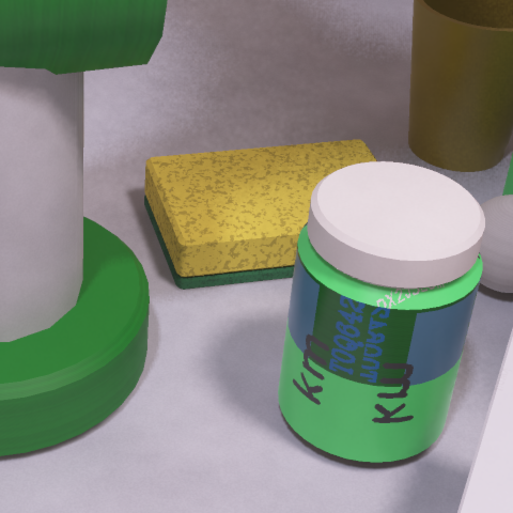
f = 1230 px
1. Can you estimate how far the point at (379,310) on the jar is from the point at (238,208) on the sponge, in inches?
5.7
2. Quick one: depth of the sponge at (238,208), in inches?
21.2
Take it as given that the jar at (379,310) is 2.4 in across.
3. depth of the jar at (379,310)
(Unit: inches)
15.6
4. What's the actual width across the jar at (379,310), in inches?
2.4
